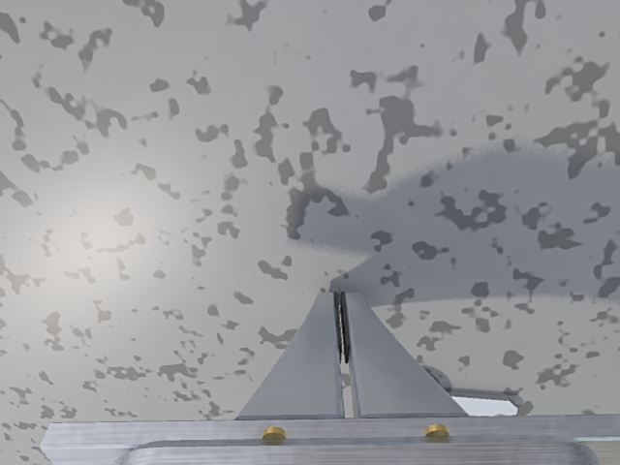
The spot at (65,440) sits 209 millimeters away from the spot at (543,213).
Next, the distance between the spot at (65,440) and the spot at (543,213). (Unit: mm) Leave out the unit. 209
